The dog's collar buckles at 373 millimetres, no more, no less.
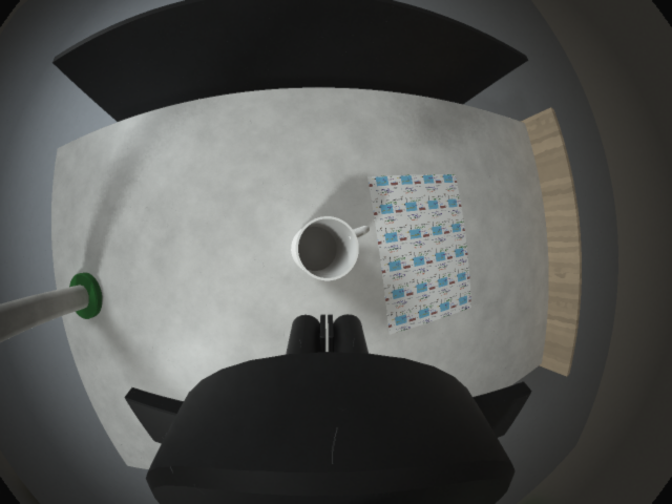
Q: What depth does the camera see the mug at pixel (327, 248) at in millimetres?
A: 421
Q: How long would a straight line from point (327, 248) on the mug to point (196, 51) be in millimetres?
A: 578
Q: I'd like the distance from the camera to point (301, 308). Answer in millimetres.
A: 416
